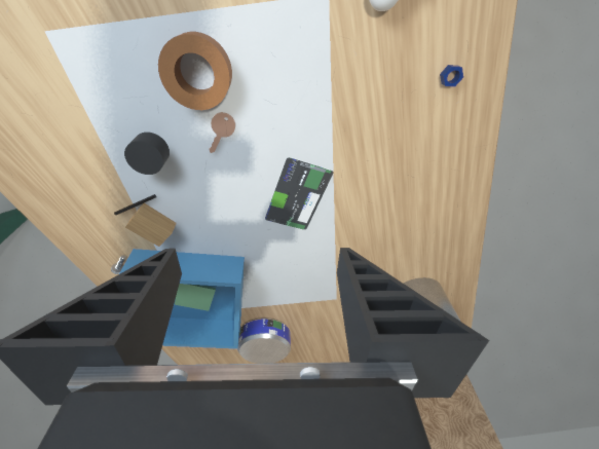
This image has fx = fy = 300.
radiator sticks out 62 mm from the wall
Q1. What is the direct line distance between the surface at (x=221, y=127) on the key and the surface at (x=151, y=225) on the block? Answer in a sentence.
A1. The distance is about 138 mm.

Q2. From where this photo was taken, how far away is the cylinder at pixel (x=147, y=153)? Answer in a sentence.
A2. The cylinder at pixel (x=147, y=153) sits about 283 mm away.

